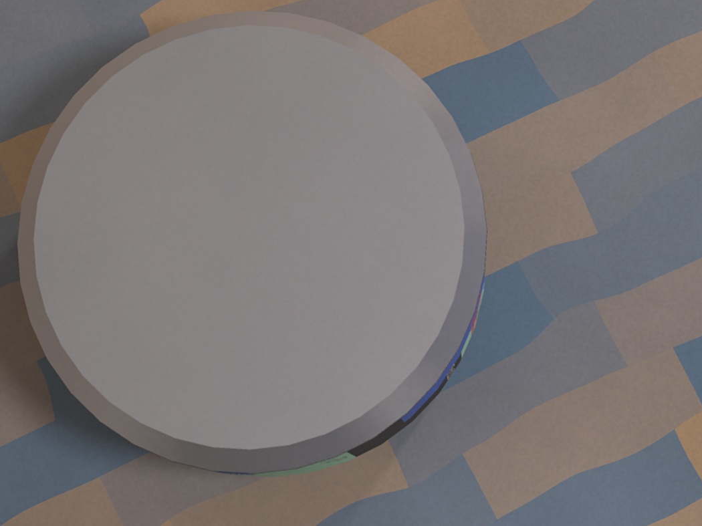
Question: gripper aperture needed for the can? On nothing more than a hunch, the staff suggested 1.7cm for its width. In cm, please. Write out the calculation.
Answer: Depth ≈ 29.1 cm
Edges: (19, 229), (485, 257)
Apparent size = √((485 − 19)² + (257 − 229)²) = 467 px
Focal length ≈ 1610 px
Actual size = depth × apparent size ÷ focal length = 29.1 × 467 ÷ 1610 = 8.4 cm
